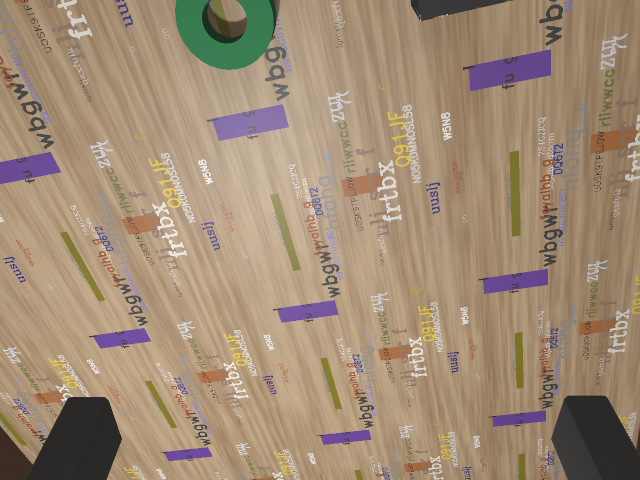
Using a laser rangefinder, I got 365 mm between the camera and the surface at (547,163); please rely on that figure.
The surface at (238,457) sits 560 mm from the camera.
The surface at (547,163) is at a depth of 365 mm.
